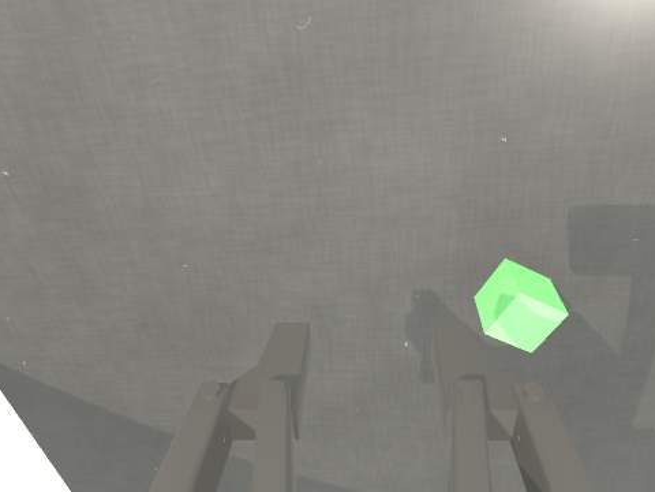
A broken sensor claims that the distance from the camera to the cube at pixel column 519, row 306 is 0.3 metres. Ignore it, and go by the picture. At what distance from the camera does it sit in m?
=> around 0.217 metres
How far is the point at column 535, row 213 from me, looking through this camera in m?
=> around 0.222 metres
